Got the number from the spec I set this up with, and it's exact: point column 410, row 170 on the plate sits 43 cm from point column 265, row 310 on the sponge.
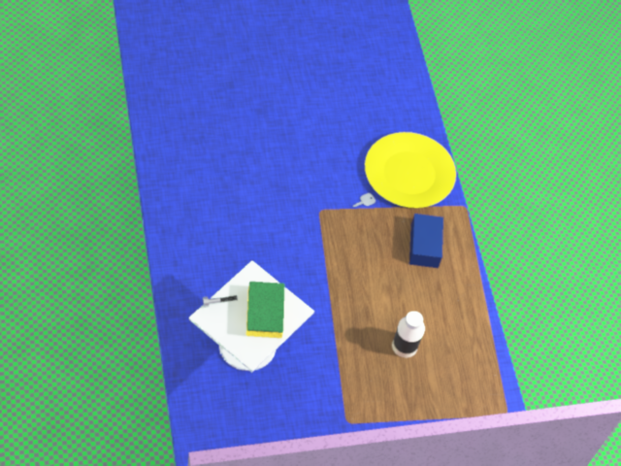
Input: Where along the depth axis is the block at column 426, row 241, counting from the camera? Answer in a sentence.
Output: The camera sees the block at column 426, row 241 at a depth of 206 cm.
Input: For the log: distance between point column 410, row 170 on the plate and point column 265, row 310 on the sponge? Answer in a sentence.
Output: Between point column 410, row 170 on the plate and point column 265, row 310 on the sponge, the distance is 43 cm.
